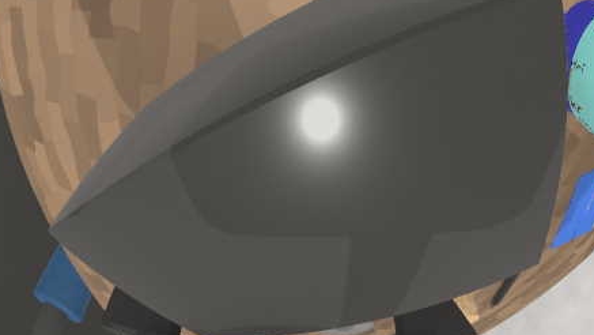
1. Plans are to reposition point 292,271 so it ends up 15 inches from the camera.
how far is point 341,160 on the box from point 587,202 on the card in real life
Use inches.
9
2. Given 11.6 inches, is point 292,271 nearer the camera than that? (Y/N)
Y
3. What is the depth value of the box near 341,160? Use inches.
1.4
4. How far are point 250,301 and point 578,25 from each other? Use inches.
5.7
